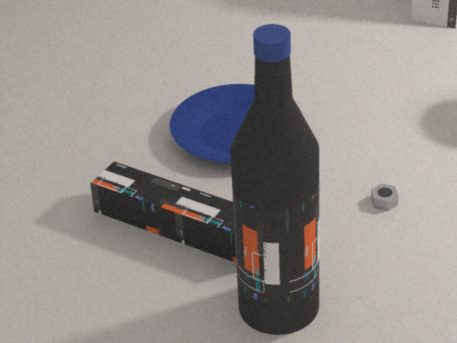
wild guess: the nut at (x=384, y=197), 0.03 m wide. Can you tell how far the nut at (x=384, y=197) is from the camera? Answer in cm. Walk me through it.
Actual size ≈ 2.7 cm
Endpoints: (371, 197), (397, 197)
Apparent size = 397 − 371 = 26 px
Focal length ≈ 1200 px
Distance = focal length × actual size ÷ apparent size = 1200 × 2.7 ÷ 26 = 124.6 cm
